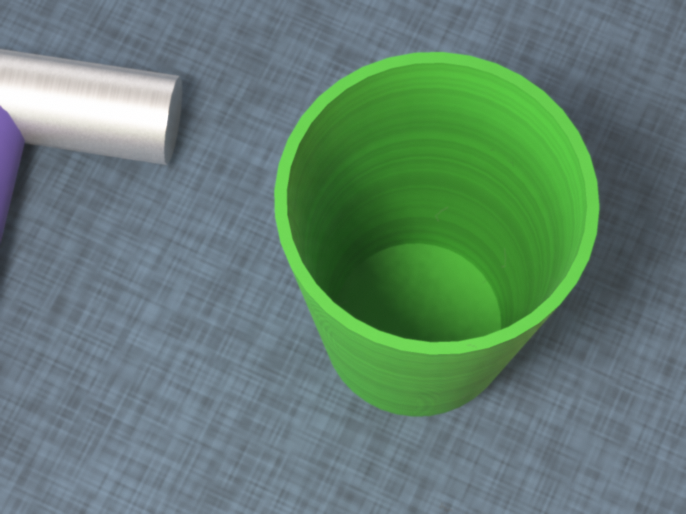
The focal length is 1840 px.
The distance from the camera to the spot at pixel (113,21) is 57.7 cm.
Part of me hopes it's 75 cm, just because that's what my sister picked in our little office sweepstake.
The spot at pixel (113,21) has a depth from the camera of 57.7 cm.
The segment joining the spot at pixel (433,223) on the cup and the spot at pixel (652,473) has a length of 9.6 cm.
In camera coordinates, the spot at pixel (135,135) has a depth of 54 cm.
